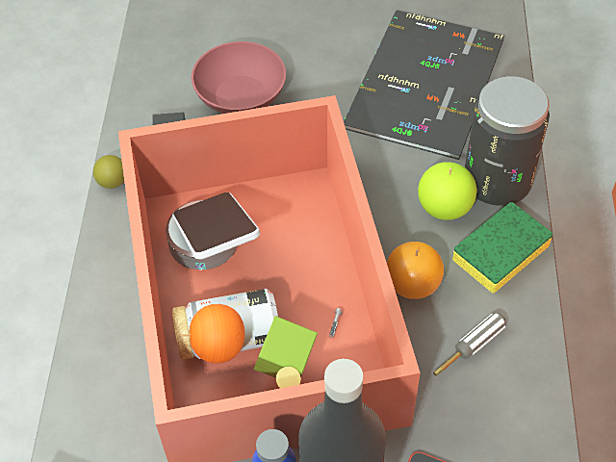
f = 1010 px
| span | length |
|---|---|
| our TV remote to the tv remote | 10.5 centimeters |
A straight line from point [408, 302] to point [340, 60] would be 40.5 centimeters long.
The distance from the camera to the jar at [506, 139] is 114.9 centimeters.
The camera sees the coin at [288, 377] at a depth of 102.9 centimeters.
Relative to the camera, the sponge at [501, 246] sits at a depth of 118.7 centimeters.
